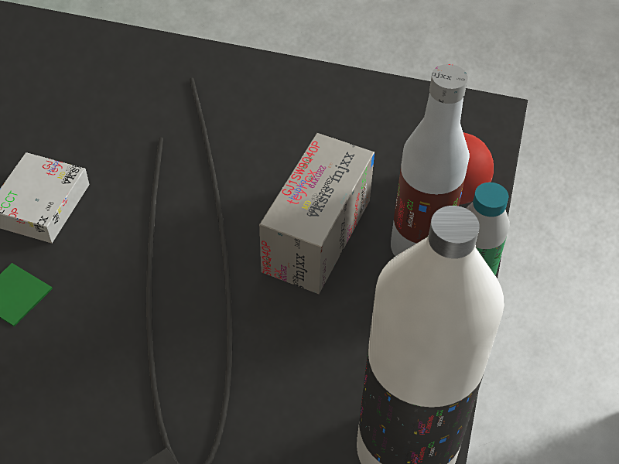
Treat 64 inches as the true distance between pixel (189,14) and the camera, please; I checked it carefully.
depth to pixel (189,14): 64 inches
